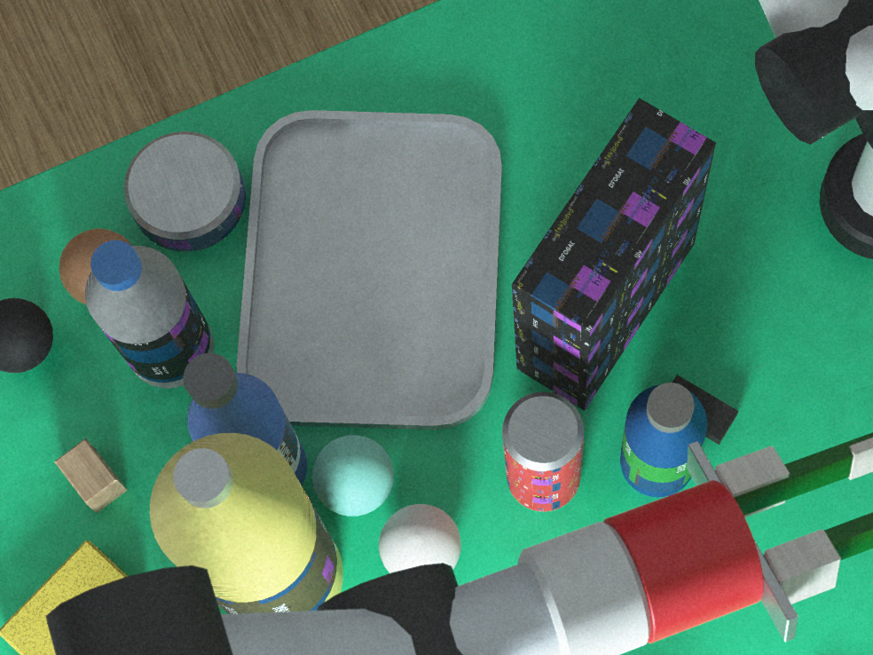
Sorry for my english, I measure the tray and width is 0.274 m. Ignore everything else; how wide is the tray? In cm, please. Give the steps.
Actual size ≈ 27.4 cm, as given
No estimate is needed, so the answer is 27.4 cm.
